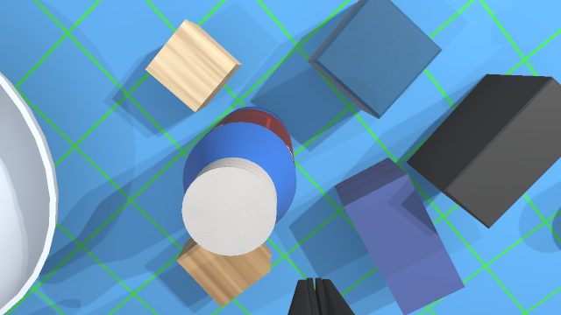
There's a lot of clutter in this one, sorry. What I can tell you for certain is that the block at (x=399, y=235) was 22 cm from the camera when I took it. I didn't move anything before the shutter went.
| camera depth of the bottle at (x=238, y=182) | 13.2 cm. |
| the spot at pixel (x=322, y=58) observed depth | 19.2 cm. |
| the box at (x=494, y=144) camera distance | 18.7 cm. |
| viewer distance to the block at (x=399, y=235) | 22 cm. |
